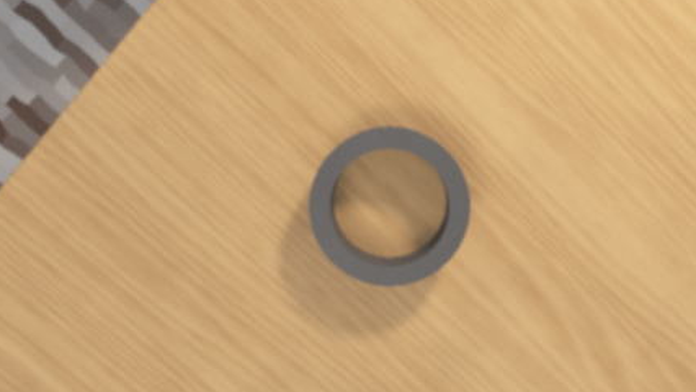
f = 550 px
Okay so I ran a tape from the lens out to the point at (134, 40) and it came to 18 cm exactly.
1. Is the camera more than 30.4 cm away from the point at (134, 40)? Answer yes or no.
No
